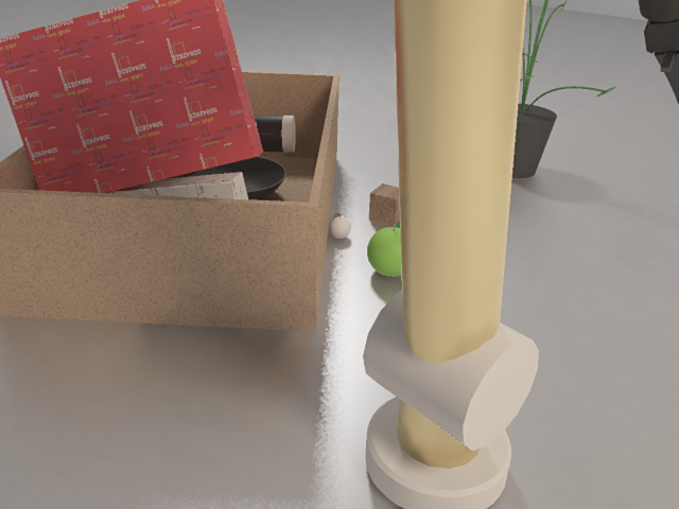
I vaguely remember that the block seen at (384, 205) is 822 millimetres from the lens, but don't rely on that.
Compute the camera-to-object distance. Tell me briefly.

Looks like 1050 millimetres.

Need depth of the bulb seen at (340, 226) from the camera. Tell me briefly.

Roughly 992 millimetres from the viewpoint.

